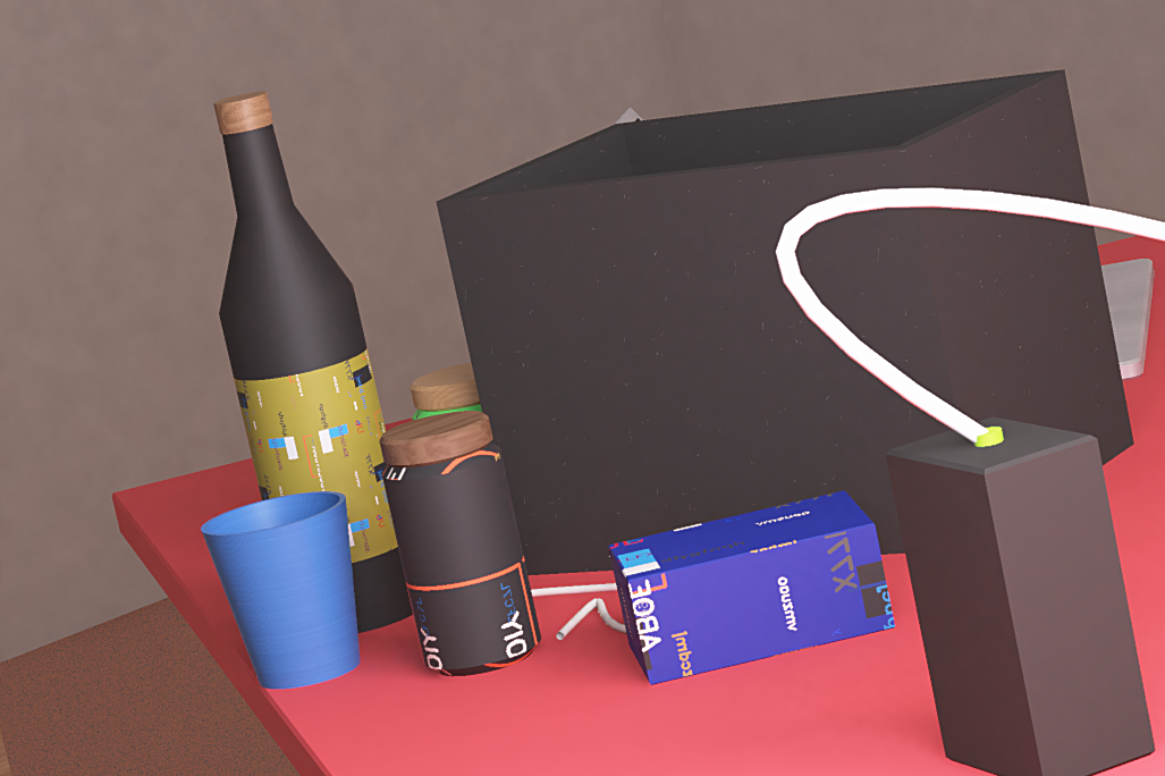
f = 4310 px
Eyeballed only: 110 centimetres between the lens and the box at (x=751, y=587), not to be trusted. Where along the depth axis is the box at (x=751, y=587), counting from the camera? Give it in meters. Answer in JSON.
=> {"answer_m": 2.16}
